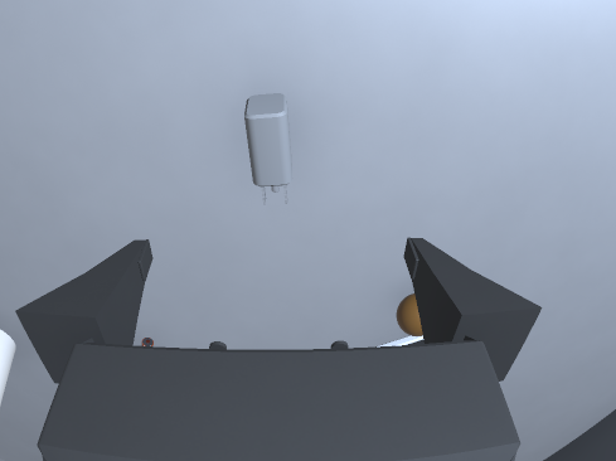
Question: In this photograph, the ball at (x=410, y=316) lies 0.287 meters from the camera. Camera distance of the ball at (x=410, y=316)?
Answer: That's 0.287 meters.

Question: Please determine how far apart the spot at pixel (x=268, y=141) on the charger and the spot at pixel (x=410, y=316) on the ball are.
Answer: 0.155 meters

